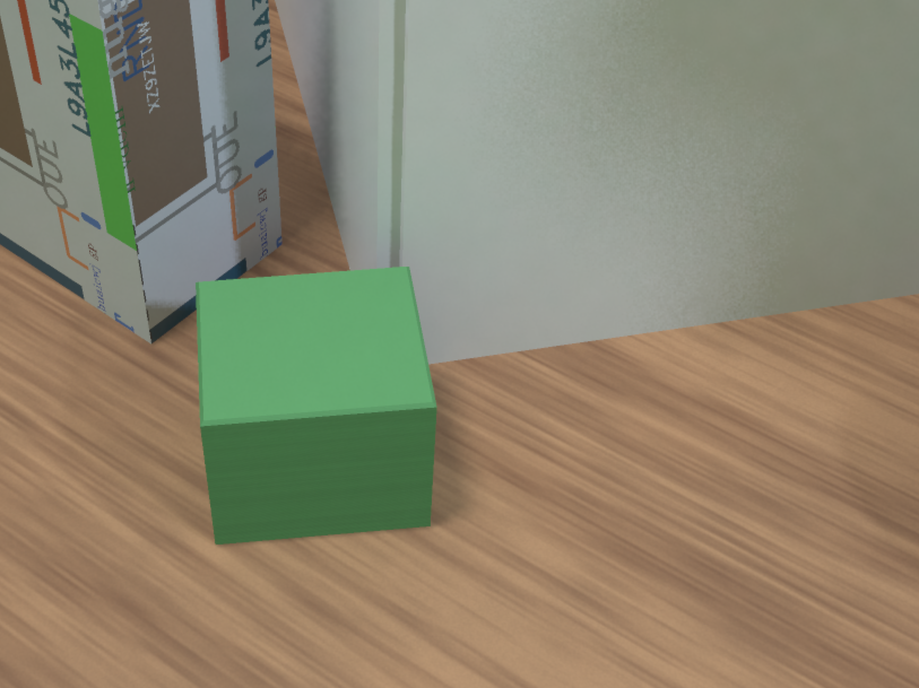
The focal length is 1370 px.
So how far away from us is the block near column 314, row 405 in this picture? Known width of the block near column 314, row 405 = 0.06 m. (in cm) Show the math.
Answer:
Actual size = 6.0 cm (from the question)
Edges: (200, 413), (434, 396)
Size in pixels = √((434 − 200)² + (413 − 396)²) = 235 px
Depth = focal length × actual size / size in pixels = 1370 × 6.0 / 235 = 35.0 cm
